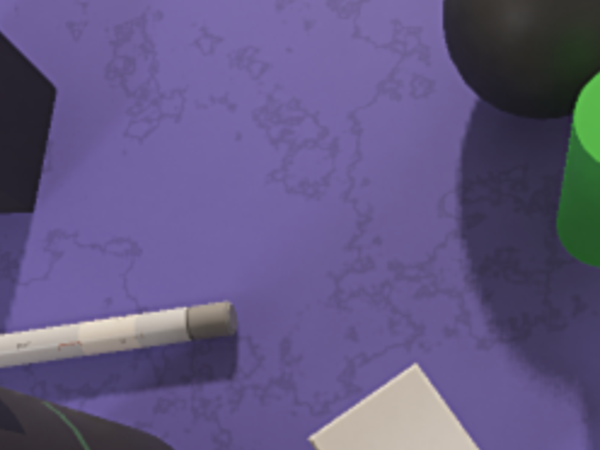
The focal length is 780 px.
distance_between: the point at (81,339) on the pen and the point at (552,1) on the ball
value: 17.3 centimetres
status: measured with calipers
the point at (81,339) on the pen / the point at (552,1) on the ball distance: 17.3 centimetres.
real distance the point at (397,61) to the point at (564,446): 14.1 centimetres.
